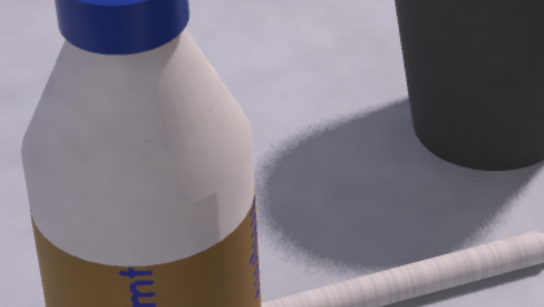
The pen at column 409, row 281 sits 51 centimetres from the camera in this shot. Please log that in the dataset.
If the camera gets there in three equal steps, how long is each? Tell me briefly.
That comes to 17 centimetres.
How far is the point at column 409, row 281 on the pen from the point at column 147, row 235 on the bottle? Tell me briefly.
14.6 centimetres
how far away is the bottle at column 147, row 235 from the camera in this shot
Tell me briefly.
38.5 centimetres from the camera.
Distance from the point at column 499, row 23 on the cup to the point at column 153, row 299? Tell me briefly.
17.3 centimetres
